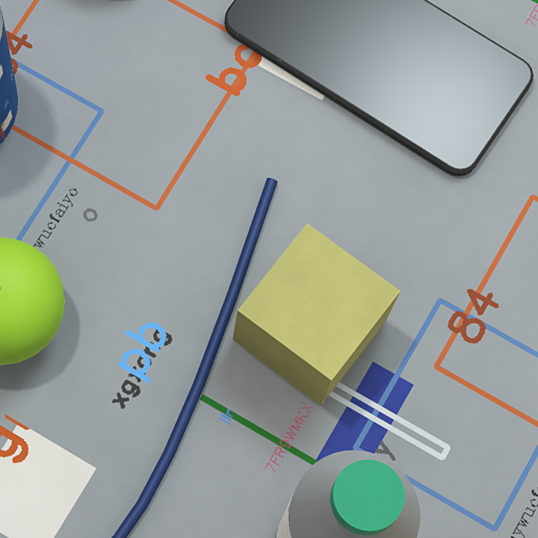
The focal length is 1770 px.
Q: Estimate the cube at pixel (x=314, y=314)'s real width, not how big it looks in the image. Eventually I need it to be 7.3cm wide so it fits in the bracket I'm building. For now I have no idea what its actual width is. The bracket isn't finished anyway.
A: 6cm
